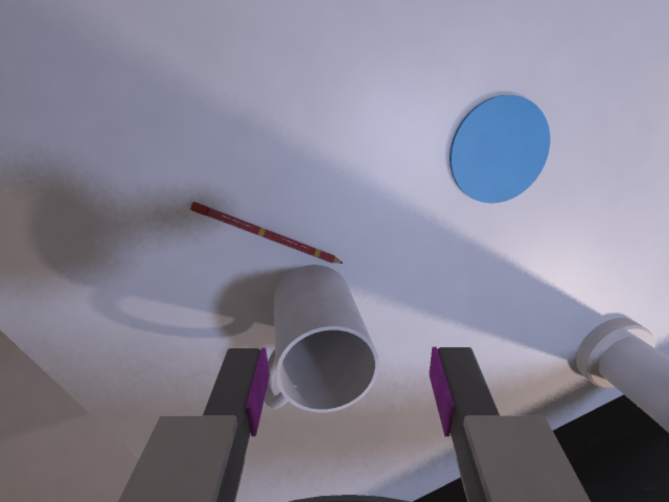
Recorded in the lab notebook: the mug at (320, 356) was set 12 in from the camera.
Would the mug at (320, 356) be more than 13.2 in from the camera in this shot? nope
